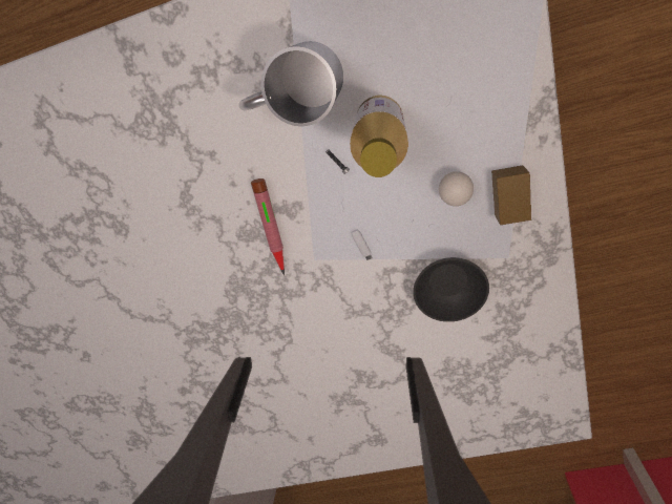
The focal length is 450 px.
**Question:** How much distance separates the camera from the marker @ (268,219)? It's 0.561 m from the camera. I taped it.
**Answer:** 0.561 m

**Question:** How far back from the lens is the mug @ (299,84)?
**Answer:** 0.495 m

